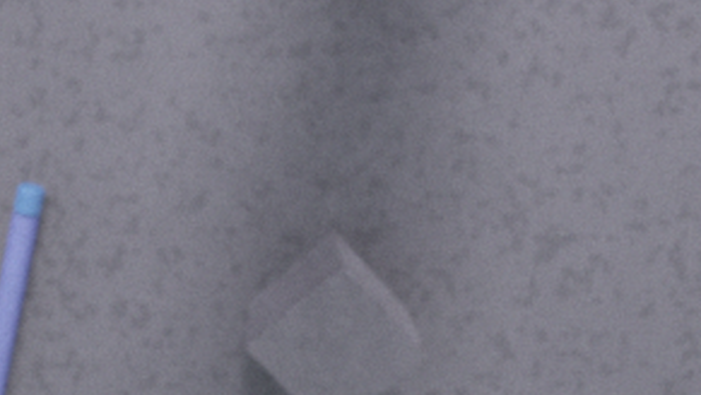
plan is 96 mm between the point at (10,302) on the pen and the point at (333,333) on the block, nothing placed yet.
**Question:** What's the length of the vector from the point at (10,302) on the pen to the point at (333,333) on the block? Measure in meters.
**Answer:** 0.108 m

